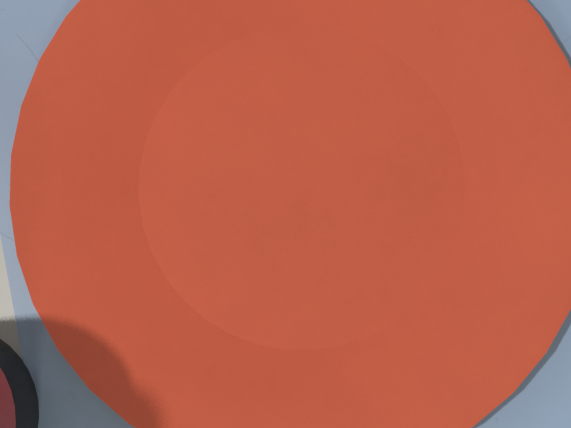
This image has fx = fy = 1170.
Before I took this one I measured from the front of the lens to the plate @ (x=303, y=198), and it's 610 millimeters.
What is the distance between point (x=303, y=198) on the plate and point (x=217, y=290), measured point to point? 66 millimeters
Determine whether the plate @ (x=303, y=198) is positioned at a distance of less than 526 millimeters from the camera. no
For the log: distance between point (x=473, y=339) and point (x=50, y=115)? 244 millimeters
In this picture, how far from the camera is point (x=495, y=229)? 601 millimeters
